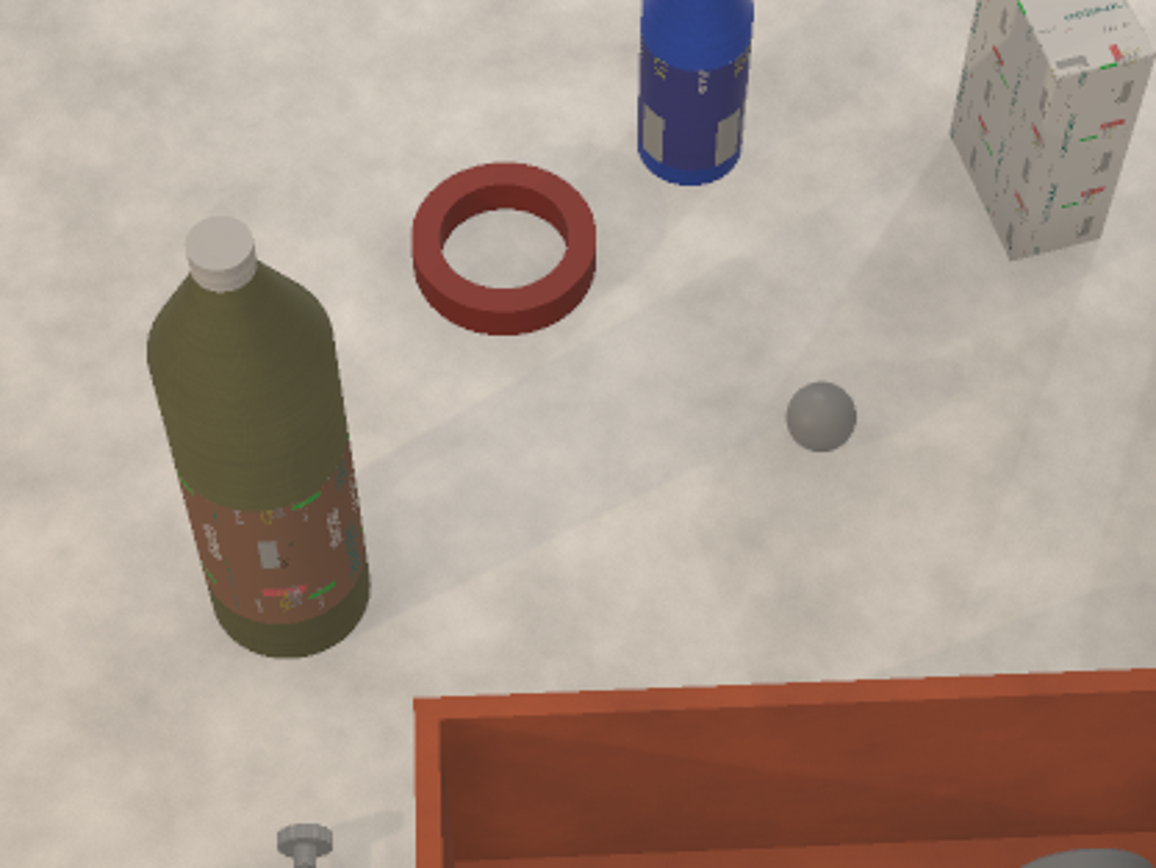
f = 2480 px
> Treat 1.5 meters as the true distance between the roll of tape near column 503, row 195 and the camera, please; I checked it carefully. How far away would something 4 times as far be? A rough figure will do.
6 meters
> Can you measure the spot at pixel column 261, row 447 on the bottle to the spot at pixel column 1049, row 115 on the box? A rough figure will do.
0.5 meters
